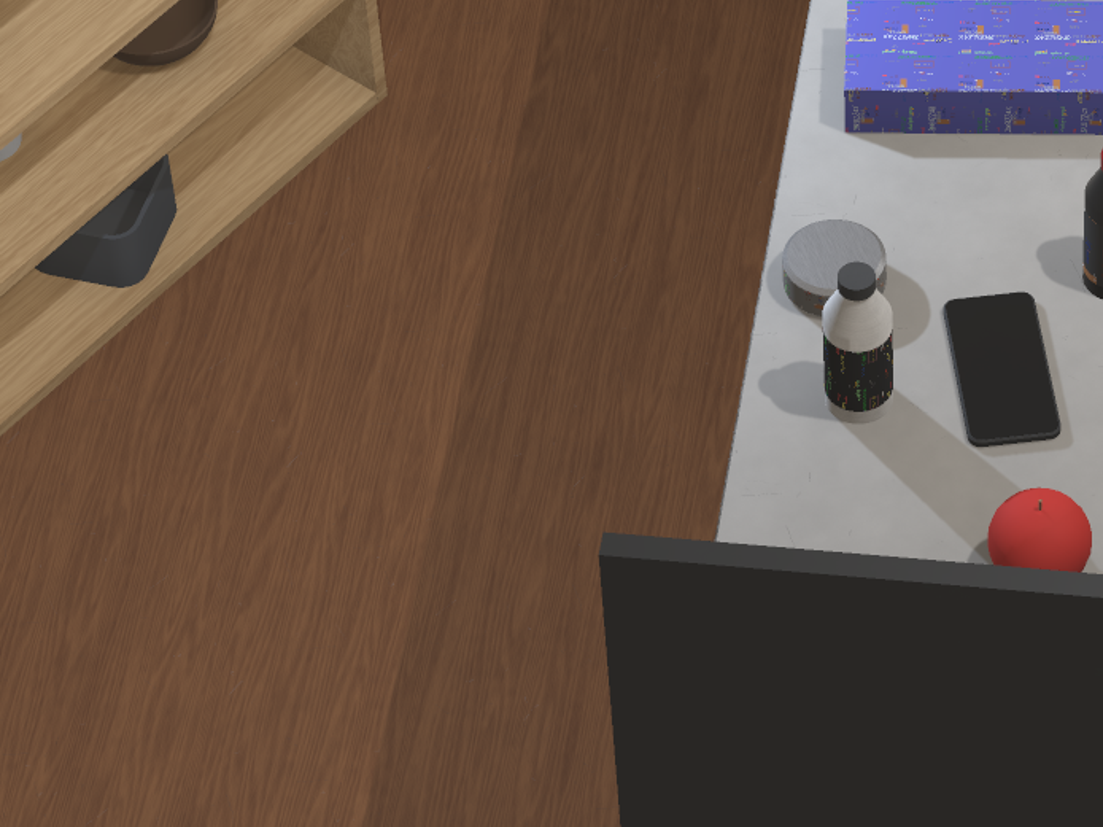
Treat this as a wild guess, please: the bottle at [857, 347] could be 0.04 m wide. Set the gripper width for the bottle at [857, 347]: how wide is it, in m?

0.06 m.

